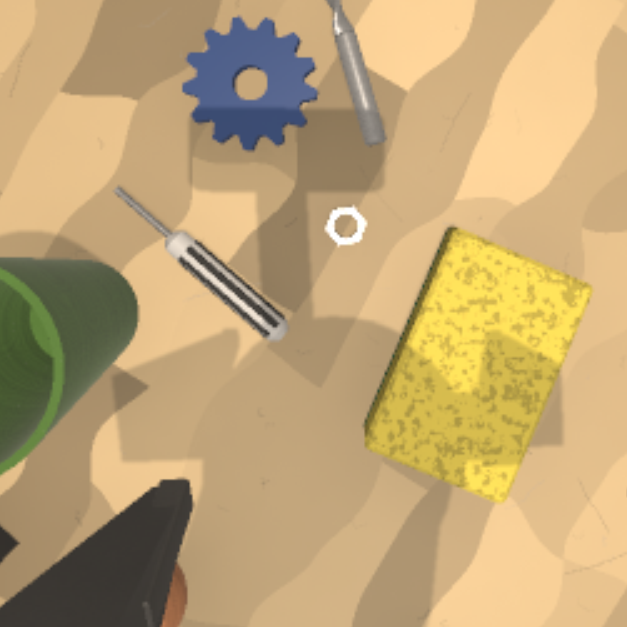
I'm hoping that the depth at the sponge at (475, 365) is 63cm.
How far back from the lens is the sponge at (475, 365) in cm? 32.4
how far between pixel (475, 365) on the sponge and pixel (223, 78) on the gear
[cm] 16.6
